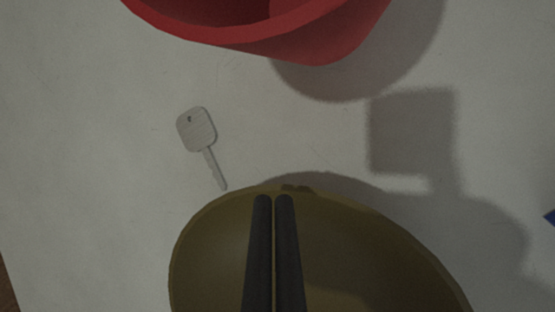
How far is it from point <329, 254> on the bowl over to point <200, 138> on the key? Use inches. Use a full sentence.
The straight-line distance between point <329, 254> on the bowl and point <200, 138> on the key is 4.4 inches.

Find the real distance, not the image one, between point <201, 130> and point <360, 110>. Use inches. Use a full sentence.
A straight line from point <201, 130> to point <360, 110> would be 4 inches long.

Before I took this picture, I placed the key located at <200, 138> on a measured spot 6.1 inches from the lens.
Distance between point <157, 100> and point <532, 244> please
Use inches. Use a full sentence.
Taking depth into account, point <157, 100> and point <532, 244> are 9.2 inches apart.

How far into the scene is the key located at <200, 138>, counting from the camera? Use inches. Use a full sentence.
The distance between the lens and the key located at <200, 138> is 6.1 inches.

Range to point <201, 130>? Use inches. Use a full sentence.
The camera sees point <201, 130> at a depth of 6 inches.

